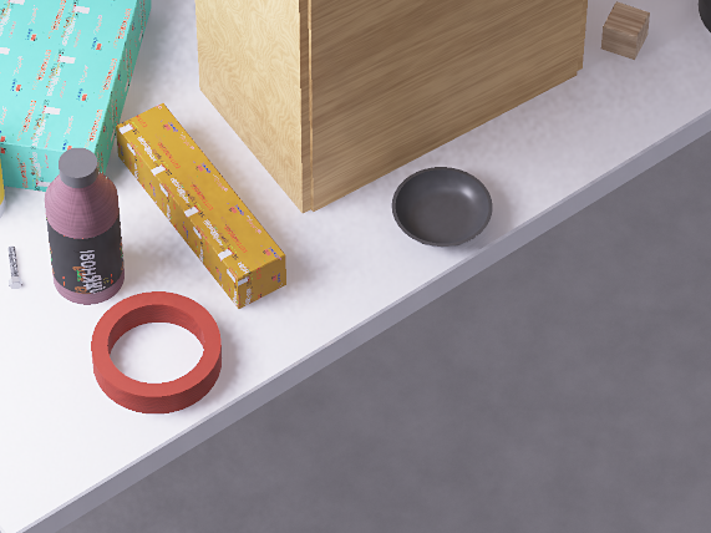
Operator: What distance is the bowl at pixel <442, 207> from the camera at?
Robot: roughly 2.97 m
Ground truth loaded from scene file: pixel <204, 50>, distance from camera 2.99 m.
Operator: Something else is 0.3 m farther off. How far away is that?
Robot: 3.29 m
